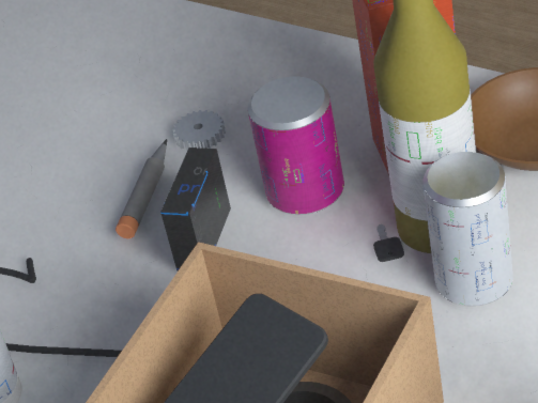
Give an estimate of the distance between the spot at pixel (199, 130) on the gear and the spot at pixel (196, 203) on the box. 0.18 m
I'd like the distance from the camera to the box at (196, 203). 1.36 m
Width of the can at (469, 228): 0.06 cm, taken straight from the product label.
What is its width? That 0.06 cm doesn't fit this picture. I'd estimate 0.06 m.
